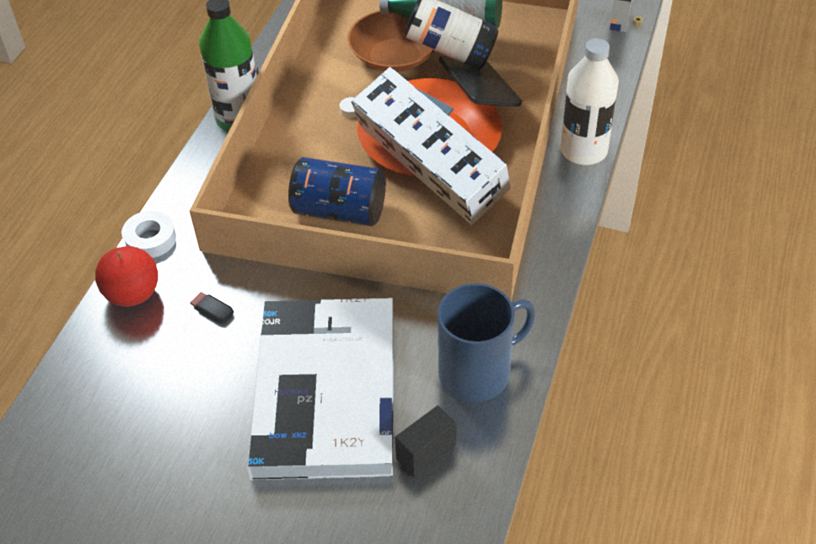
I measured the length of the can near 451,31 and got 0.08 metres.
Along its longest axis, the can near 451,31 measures 0.08 metres.
